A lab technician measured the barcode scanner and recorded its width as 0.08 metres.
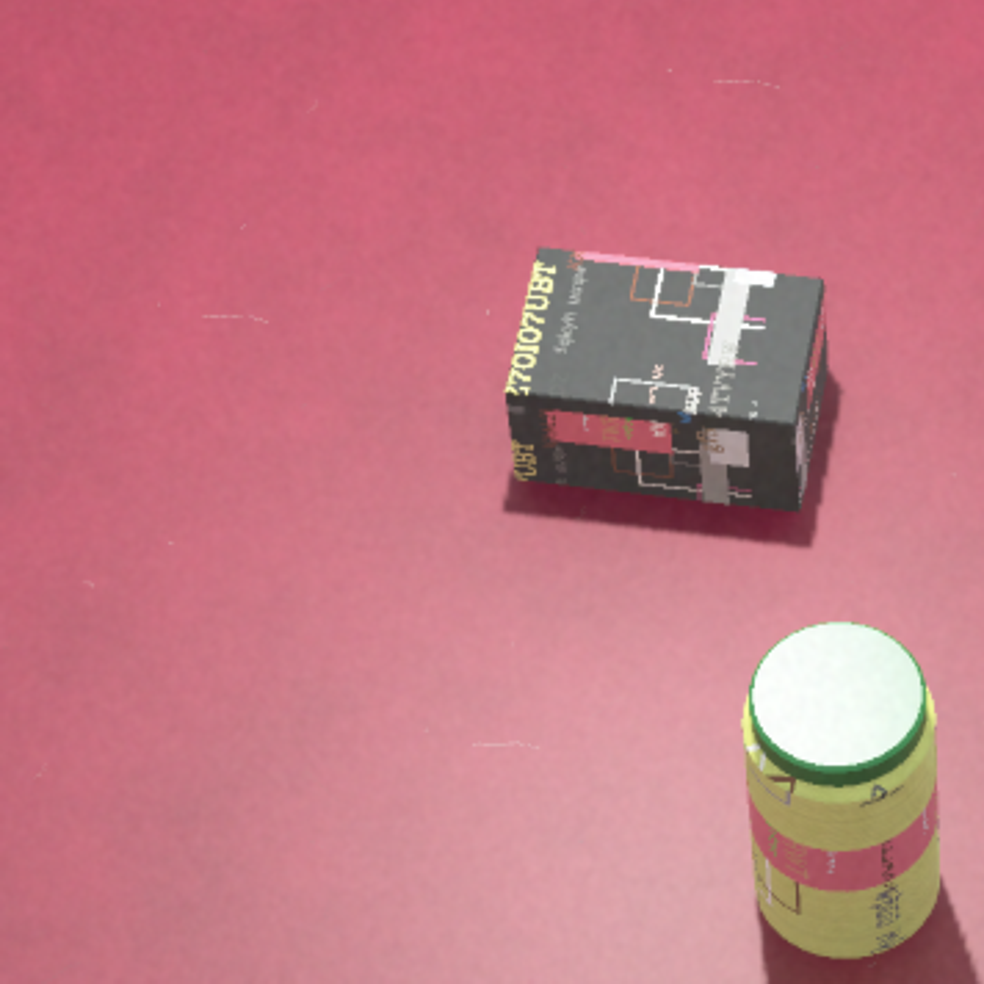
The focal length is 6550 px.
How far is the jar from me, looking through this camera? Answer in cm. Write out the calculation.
Physical span ≈ 7.6 cm
Opposite edges: (748, 793), (936, 787)
Apparent span = √((936 - 748)² + (793 - 787)²) = 188 px
Depth = focal length × physical span / apparent span = 6550 × 7.6 / 188 = 264.8 cm
